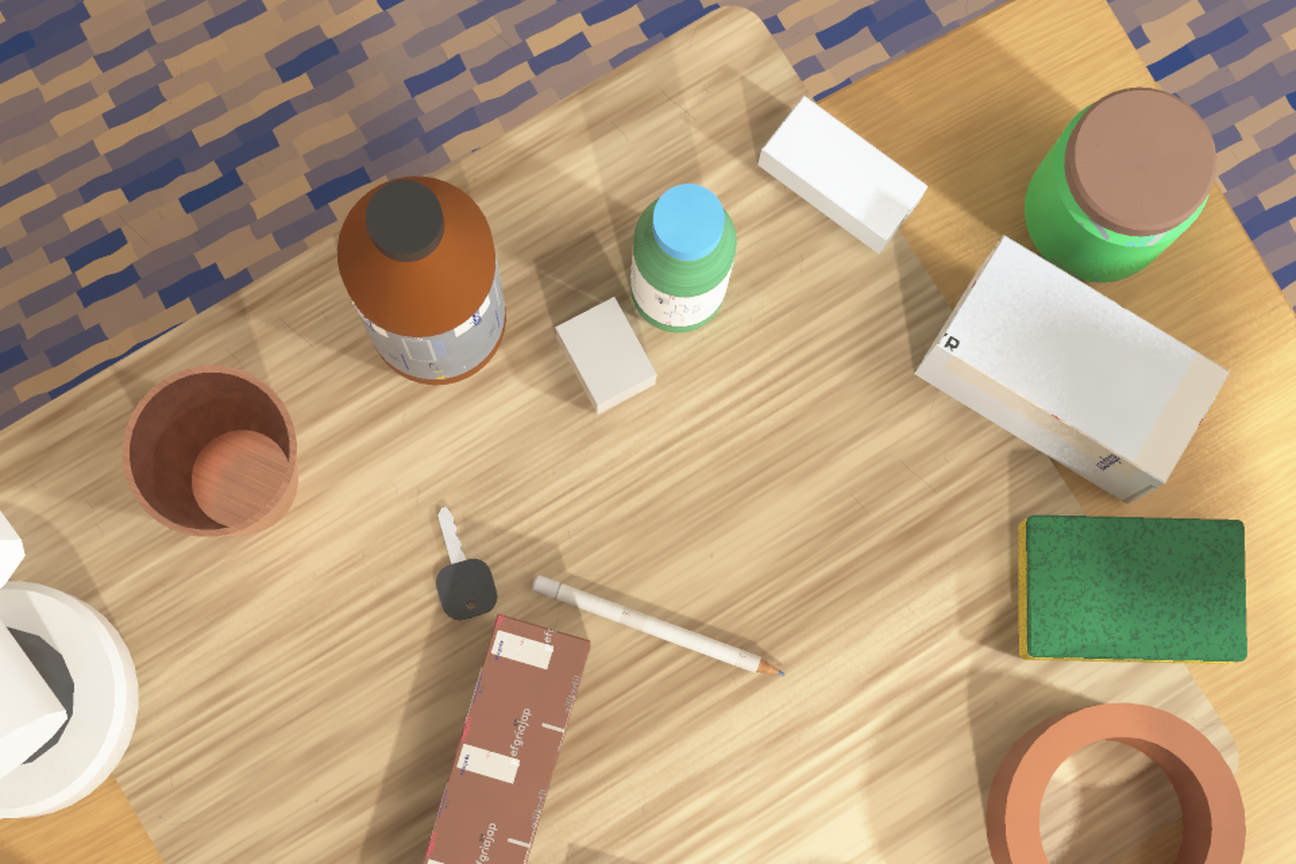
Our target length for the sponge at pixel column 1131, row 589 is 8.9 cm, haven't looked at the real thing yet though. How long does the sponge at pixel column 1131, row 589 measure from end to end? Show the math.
Depth ~ 100.1 cm
Edges: (1019, 587), (1245, 592)
Size in the image = sqrt((1245 - 1019)**2 + (592 - 587)**2) = 226 px
Focal length ~ 2200 px
Real size = depth * size in the image / focal length = 100.1 * 226 / 2200 = 10.3 cm
